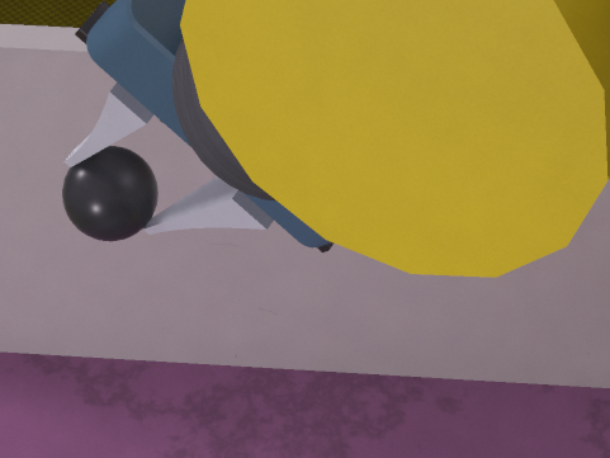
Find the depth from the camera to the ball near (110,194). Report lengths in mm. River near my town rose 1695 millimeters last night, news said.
About 594 millimeters.
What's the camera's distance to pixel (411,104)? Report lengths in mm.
About 328 millimeters.
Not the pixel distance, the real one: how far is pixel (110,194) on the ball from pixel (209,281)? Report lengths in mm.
About 324 millimeters.
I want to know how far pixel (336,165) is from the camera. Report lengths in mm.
About 352 millimeters.
